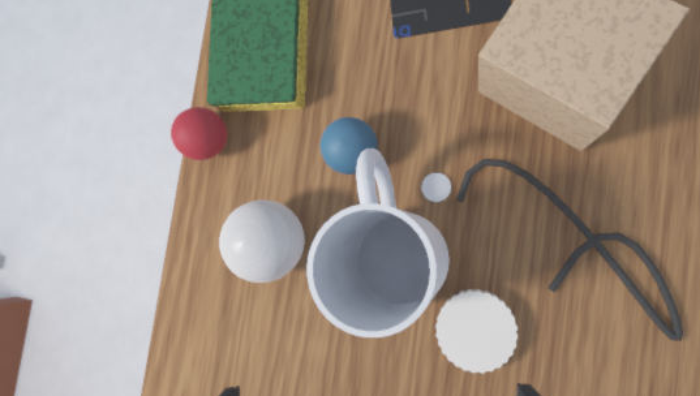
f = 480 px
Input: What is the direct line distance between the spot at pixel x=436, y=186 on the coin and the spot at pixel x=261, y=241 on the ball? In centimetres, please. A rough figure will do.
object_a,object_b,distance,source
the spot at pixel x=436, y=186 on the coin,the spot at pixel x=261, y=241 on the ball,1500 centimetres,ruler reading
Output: It looks closer to 12 centimetres, so I'd double-check that 1500 centimetres.
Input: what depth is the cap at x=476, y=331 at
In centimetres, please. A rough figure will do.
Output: Approximately 31 centimetres
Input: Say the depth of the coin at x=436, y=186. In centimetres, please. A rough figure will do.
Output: Approximately 33 centimetres
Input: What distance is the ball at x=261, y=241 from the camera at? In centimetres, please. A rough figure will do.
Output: Approximately 31 centimetres
